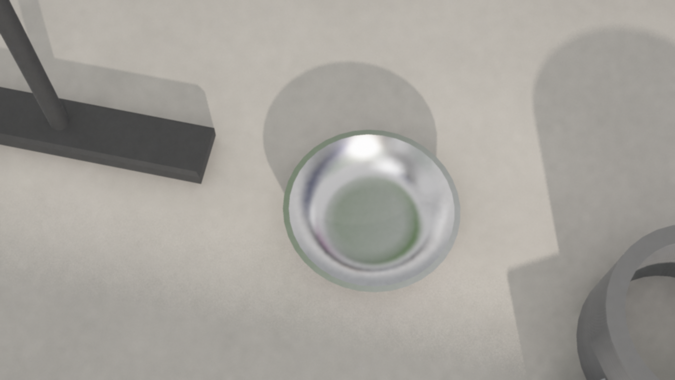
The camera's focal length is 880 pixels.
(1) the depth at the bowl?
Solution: 455 millimetres
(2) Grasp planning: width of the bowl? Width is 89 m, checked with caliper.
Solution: That 89 m doesn't fit this picture. I'd estimate 89 millimetres.
